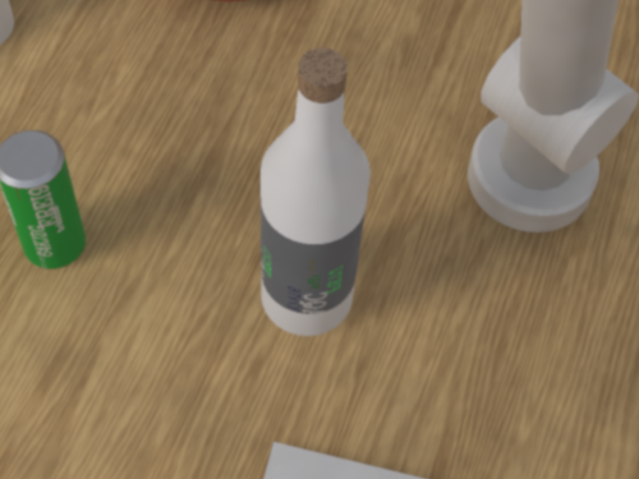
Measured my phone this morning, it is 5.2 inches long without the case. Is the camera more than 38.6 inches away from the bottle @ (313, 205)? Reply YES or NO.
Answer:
NO.
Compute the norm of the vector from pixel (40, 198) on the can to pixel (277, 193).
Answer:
7.9 inches.
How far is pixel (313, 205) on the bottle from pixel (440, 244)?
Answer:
9.5 inches.
